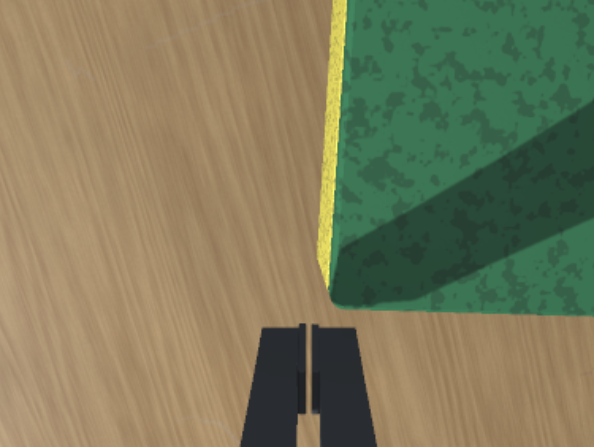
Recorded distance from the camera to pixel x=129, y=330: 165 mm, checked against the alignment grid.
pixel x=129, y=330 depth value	165 mm.
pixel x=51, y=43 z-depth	150 mm.
